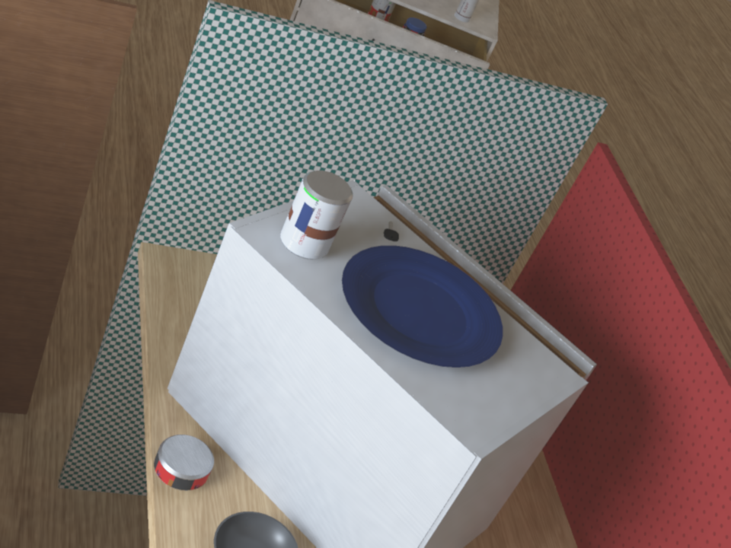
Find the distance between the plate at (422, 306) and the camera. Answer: approx. 165 centimetres
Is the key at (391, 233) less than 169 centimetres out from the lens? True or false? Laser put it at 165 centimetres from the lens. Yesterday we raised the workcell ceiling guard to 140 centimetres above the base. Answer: true
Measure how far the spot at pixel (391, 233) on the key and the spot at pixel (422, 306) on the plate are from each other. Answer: approx. 15 centimetres
